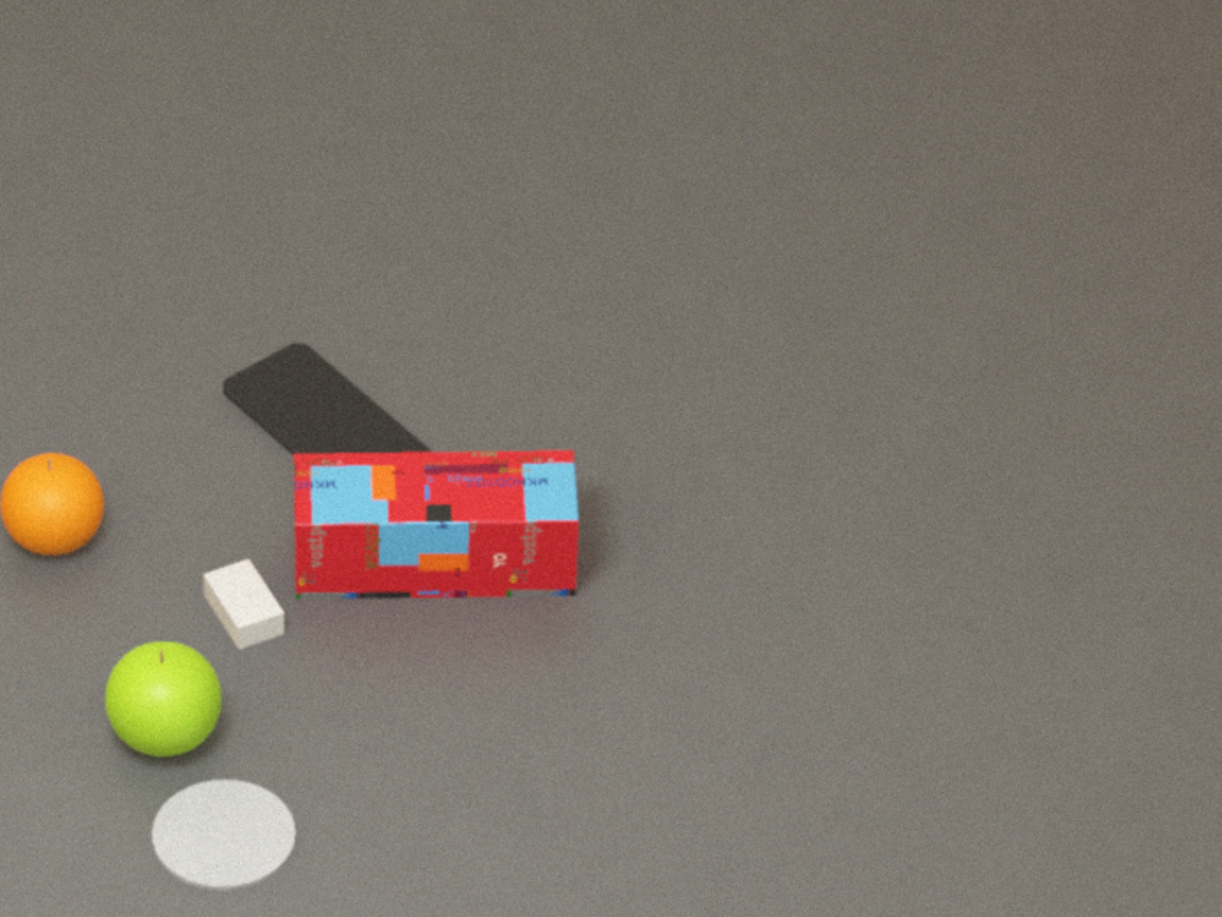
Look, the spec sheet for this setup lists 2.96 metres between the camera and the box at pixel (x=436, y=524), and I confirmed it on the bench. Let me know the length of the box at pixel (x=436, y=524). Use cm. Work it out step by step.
Depth ≈ 296.0 cm (your figure)
Edge pixels: (294, 526), (577, 523)
Apparent size = √((577 - 294)² + (526 - 523)²) = 283 px
Focal length ≈ 4880 px
Actual size = depth · apparent size / focal length = 296.0 · 283 / 4880 = 17.2 cm
